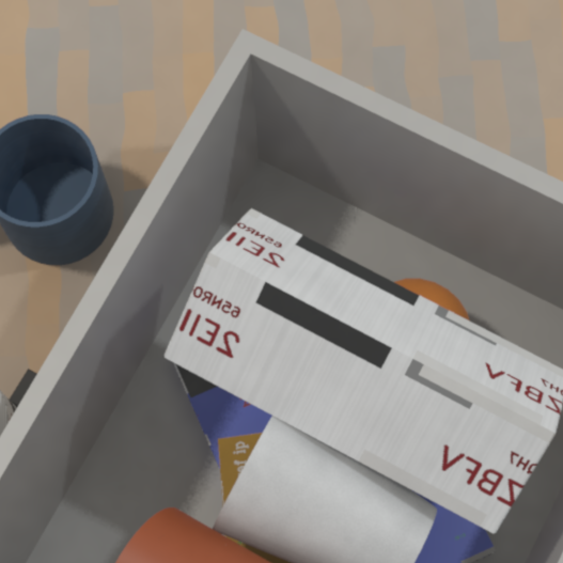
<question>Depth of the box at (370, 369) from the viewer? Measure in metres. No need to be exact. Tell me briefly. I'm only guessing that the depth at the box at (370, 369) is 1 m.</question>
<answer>Estimated at 0.75 m.</answer>
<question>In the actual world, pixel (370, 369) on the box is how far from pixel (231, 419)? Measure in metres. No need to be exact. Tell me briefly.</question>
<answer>Straight line: 0.21 m.</answer>
